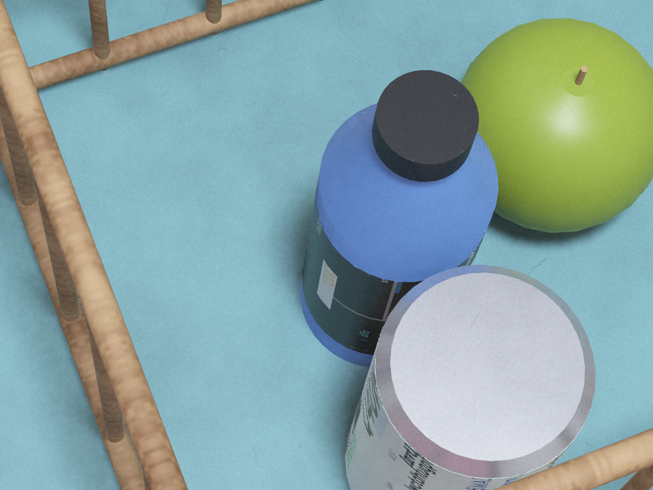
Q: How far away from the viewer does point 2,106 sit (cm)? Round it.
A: 58 cm
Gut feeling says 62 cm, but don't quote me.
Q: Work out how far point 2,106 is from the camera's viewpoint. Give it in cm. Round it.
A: 58 cm
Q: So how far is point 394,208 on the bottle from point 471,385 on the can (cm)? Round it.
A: 6 cm
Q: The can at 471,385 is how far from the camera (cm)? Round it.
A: 53 cm
